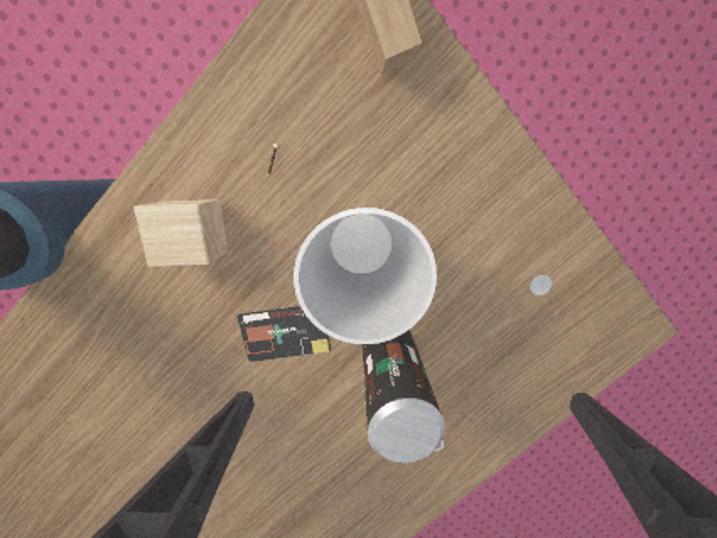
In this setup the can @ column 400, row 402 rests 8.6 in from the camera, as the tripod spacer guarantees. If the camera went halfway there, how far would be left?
4.3 in
